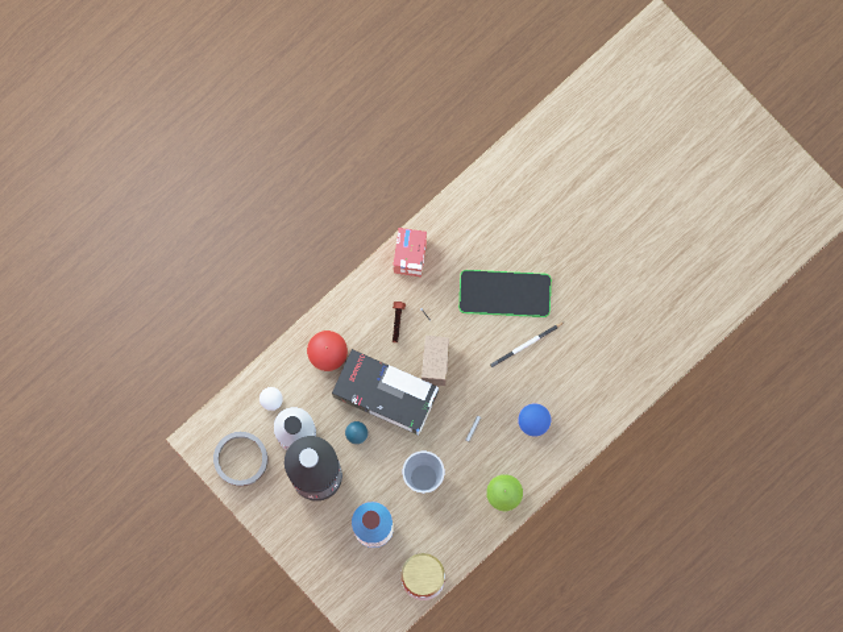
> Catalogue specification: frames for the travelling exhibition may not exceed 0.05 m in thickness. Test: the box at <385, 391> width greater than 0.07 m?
yes
